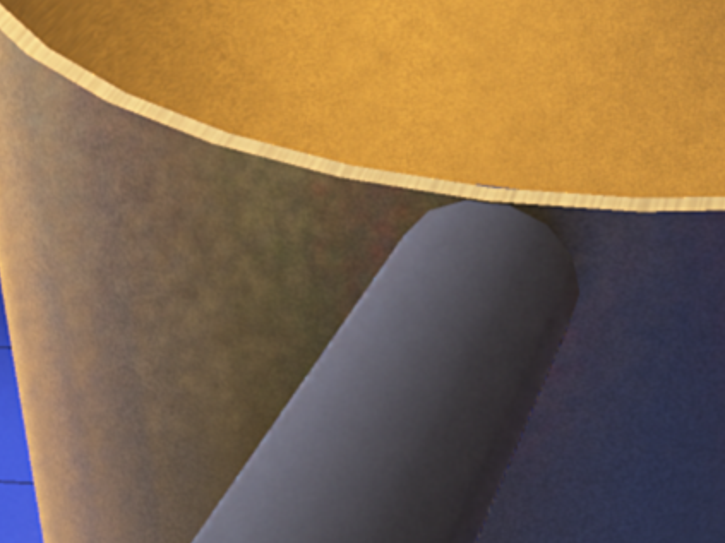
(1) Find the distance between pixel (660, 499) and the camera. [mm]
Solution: 259
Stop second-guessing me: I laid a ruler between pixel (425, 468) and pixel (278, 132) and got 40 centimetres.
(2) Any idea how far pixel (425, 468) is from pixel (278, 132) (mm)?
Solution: 400
